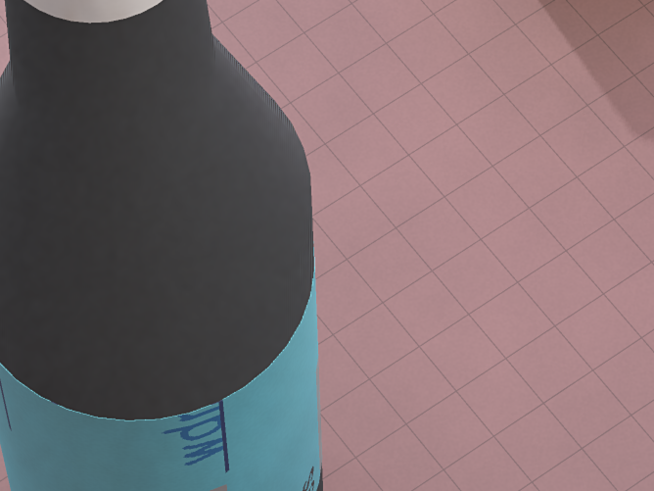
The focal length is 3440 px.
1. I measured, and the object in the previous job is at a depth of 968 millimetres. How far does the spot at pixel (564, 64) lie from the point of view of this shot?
Seen from the camera, the spot at pixel (564, 64) lies at a depth of 744 millimetres.
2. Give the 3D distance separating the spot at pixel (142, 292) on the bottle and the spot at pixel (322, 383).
The vector from the spot at pixel (142, 292) on the bottle to the spot at pixel (322, 383) has a length of 165 millimetres.
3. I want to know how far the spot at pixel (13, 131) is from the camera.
Along the camera's viewing axis, the spot at pixel (13, 131) is 537 millimetres out.
